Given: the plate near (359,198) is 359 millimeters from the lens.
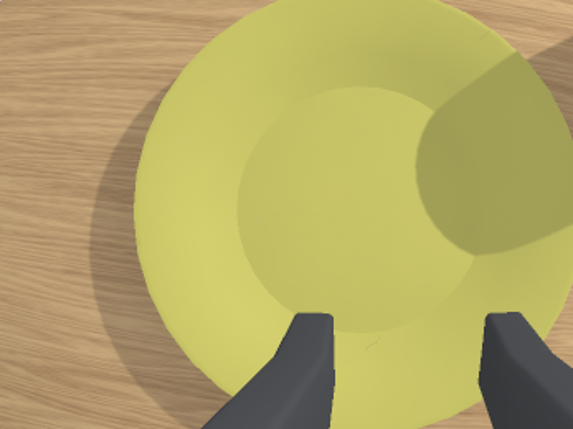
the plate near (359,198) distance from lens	359 millimeters
